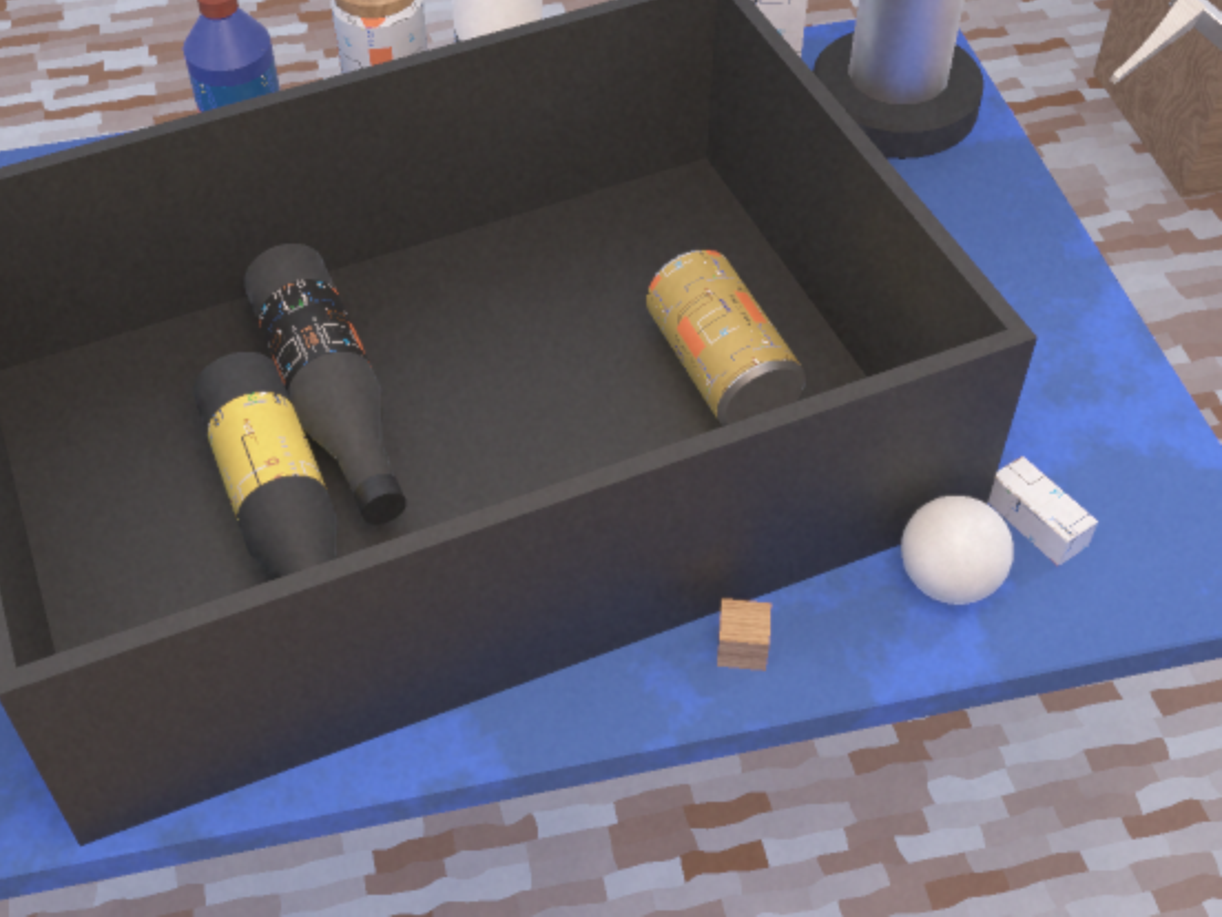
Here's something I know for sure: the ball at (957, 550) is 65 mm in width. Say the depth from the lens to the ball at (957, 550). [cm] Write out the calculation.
True size = 6.5 cm (as stated)
Opposite edges: (902, 550), (1012, 550)
Apparent size = 1012 − 902 = 110 px
Focal length ≈ 1610 px
Depth = focal length × true size / apparent size = 1610 × 6.5 / 110 = 95.1 cm
